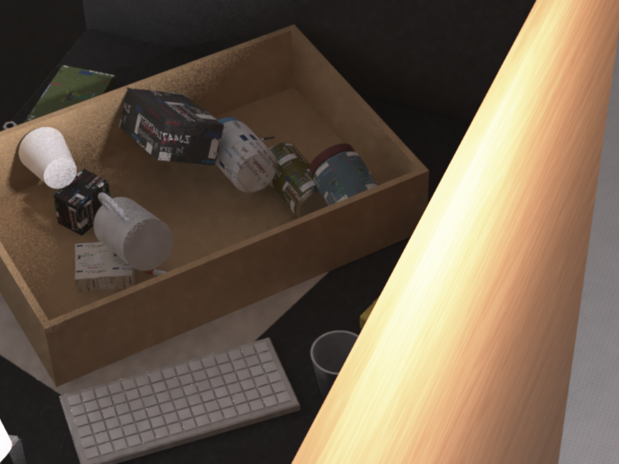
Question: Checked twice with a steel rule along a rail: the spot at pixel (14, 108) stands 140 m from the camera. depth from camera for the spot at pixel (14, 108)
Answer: About 3.7 m, going by the photo. Is 140 m a typo?

